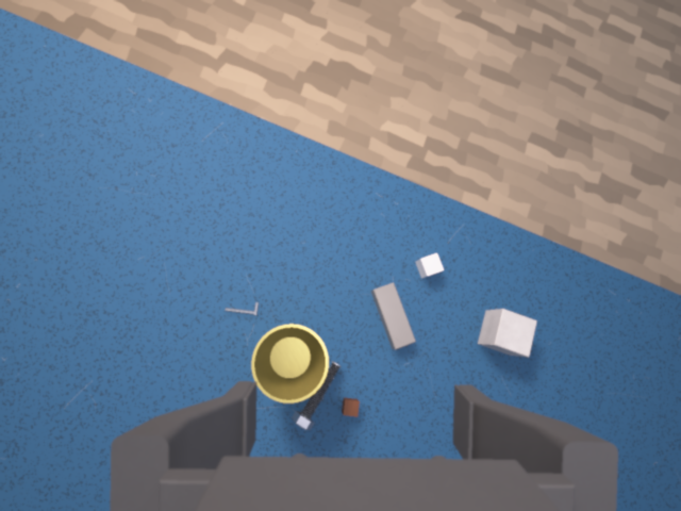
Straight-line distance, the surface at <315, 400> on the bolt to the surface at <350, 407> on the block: 46 mm.
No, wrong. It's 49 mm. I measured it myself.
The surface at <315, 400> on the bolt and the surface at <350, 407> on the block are 49 mm apart.
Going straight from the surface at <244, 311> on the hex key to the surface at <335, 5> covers 1636 mm.
